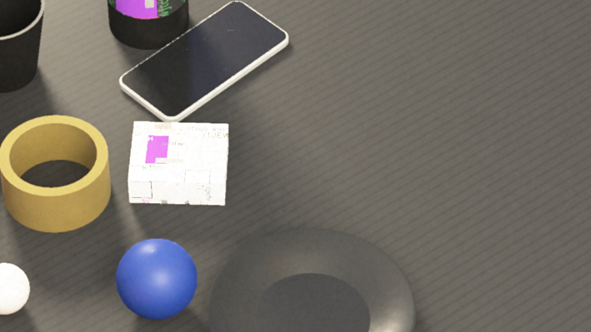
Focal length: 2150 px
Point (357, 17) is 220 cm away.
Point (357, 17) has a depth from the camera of 220 cm.
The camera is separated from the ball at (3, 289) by 191 cm.
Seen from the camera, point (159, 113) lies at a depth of 210 cm.
